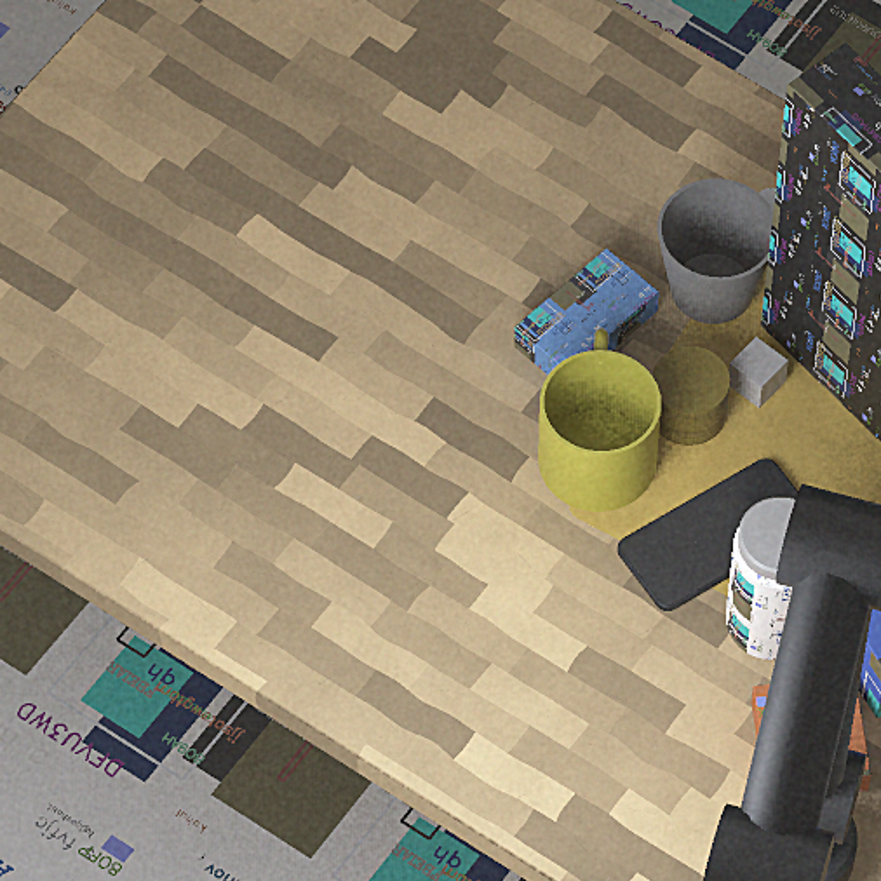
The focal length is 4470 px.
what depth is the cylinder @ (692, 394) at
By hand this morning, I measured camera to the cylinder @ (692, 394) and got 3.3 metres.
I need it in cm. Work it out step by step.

Distance: about 330.0 cm (as stated)
There's nothing to calculate: the depth is 330.0 cm.
